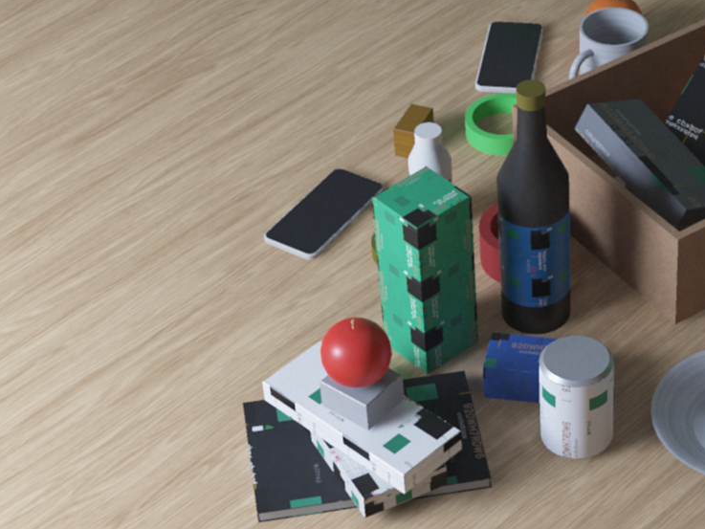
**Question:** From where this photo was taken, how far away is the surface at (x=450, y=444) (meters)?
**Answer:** Approx. 2.14 metres

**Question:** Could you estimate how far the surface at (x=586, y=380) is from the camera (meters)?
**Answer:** Approx. 2.13 metres

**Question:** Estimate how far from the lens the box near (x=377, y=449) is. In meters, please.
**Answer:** Approx. 2.13 metres

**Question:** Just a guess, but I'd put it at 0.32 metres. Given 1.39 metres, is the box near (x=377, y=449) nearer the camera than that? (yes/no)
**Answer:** No

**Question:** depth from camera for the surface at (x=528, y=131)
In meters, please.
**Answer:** Approx. 2.19 metres

